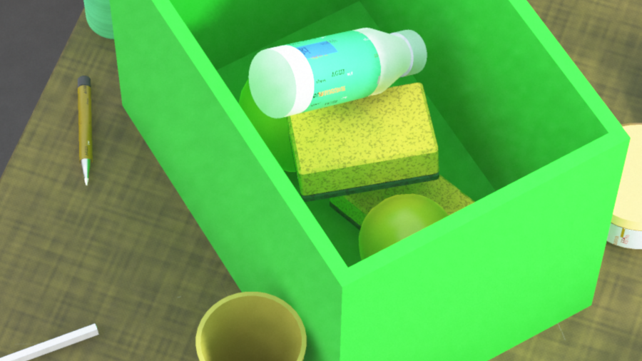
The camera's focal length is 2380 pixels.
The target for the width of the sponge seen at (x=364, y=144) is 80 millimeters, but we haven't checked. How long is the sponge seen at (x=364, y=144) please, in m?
0.09
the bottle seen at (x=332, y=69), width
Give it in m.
0.04
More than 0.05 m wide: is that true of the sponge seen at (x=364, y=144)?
Yes
